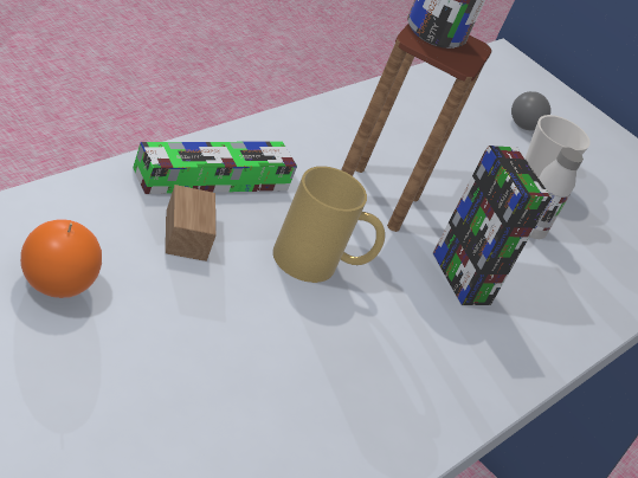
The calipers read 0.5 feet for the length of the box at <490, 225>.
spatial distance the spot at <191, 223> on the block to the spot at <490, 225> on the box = 0.9 feet
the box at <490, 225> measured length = 0.5 feet
